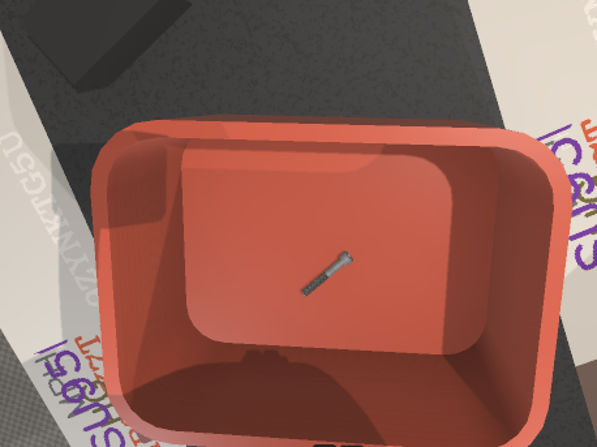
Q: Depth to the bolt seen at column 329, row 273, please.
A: Looks like 243 mm.
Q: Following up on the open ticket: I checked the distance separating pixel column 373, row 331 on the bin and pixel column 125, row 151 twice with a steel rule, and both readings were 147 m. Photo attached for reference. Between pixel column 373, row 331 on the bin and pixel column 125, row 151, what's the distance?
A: That 147 m doesn't fit this picture. I'd estimate 147 mm.
